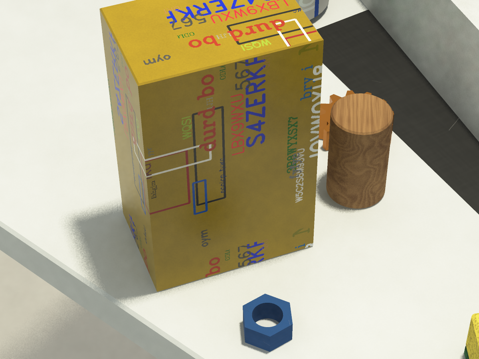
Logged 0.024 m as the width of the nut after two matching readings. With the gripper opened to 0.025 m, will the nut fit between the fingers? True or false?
true
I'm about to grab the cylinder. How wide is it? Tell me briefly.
0.032 m
